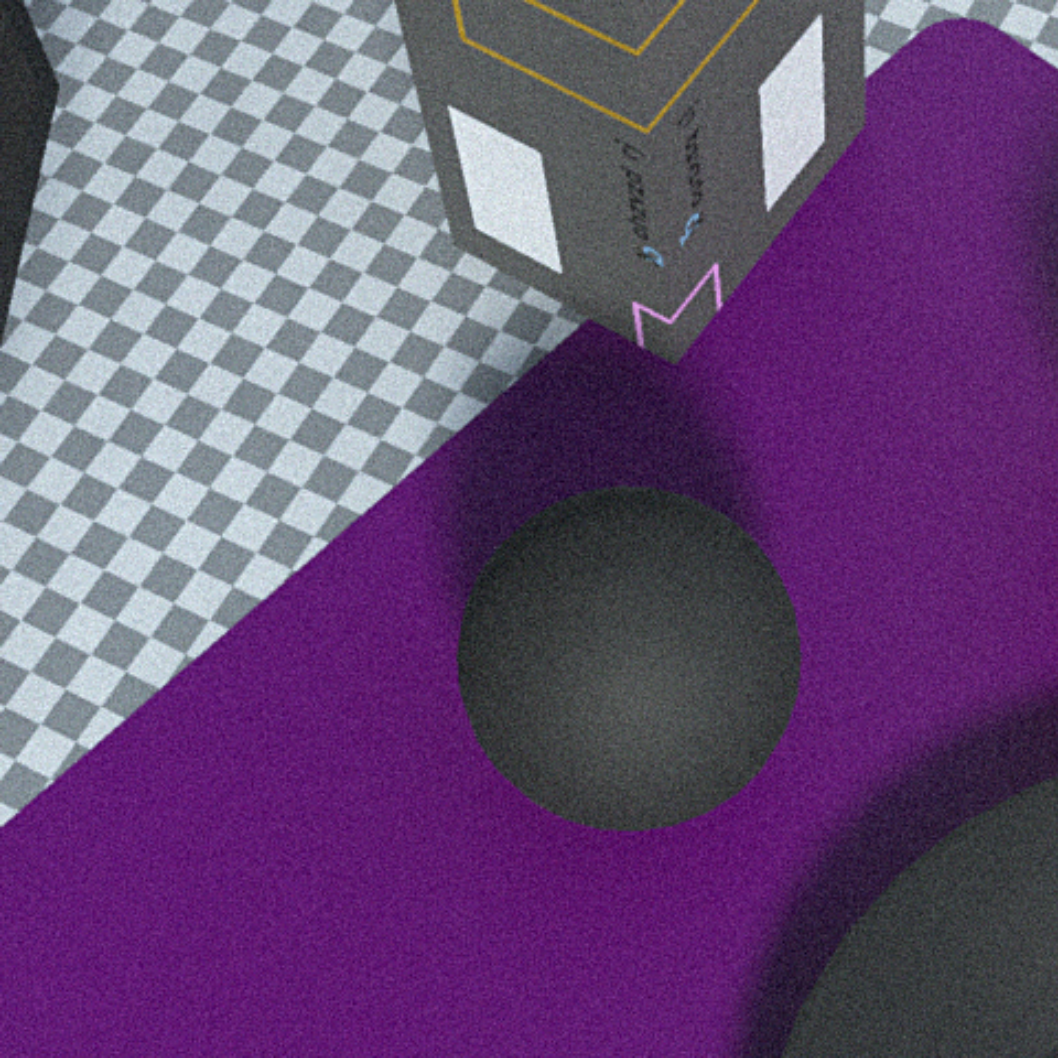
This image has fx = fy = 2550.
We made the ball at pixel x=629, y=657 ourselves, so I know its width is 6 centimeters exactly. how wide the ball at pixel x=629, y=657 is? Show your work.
Actual size = 6.0 cm (given)
Answer: 6.0 cm
